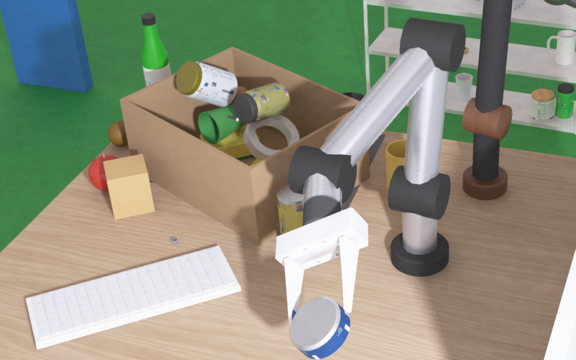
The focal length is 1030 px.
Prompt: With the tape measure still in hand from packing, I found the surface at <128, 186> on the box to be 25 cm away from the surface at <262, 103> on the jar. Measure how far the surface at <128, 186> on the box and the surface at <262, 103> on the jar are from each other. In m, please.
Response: 0.25 meters.

